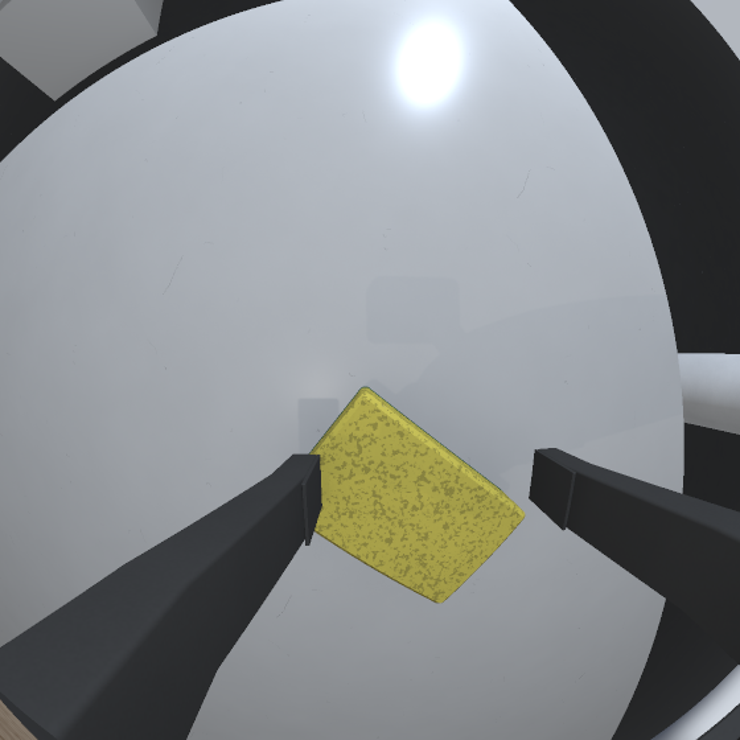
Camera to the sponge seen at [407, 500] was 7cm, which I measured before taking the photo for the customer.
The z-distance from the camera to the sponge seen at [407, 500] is 7cm.
